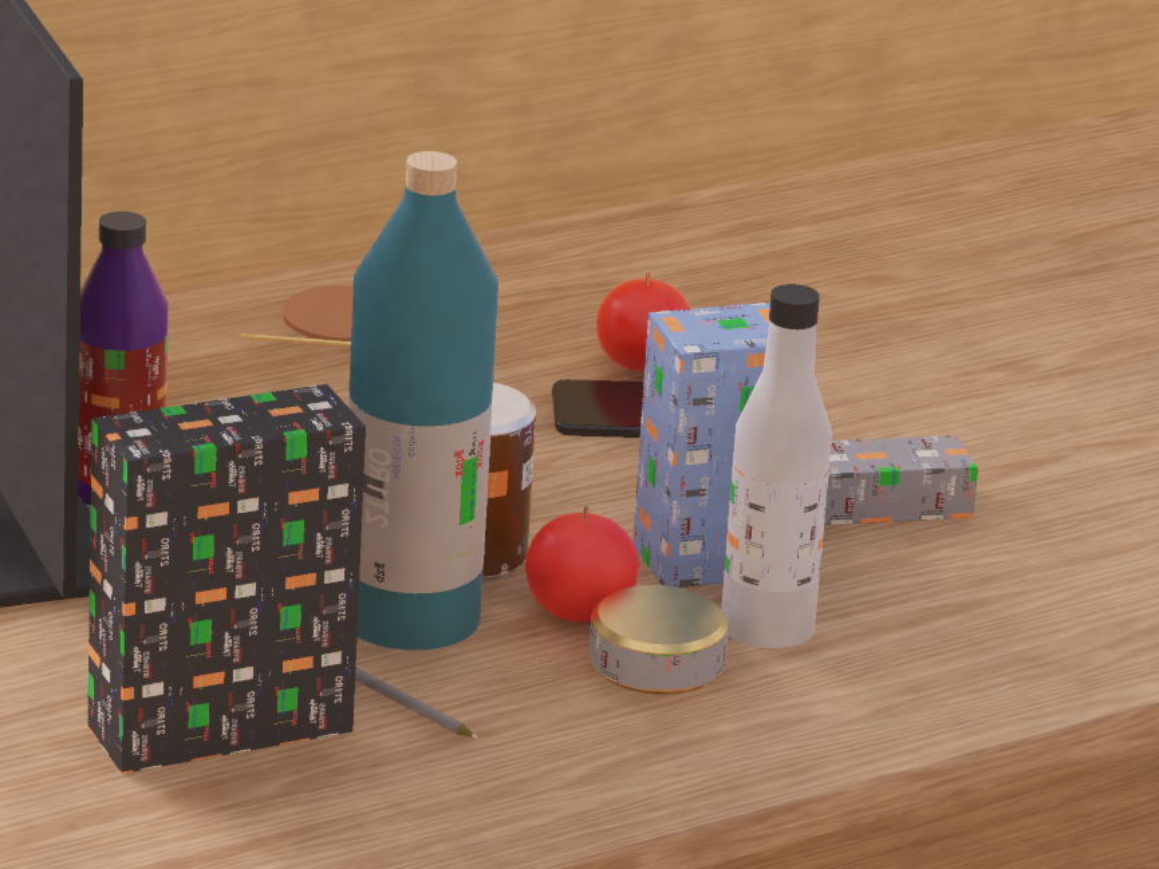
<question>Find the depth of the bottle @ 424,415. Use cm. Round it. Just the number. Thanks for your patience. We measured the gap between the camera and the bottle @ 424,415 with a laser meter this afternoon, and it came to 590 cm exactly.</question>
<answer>590</answer>
